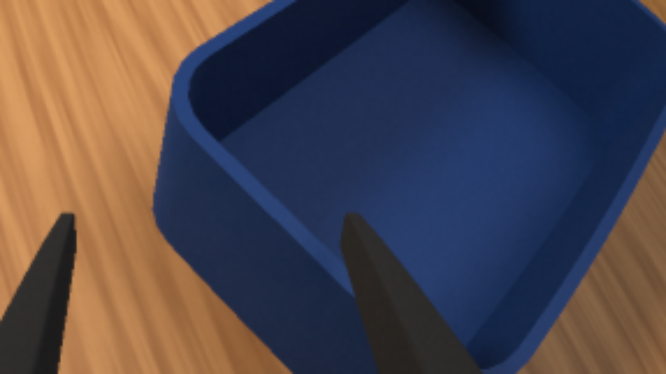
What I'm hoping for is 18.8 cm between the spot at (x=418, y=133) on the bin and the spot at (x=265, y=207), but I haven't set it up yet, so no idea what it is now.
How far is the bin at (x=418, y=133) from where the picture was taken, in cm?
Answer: 24.5 cm
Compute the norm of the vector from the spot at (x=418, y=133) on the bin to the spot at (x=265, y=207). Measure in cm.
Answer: 10.8 cm
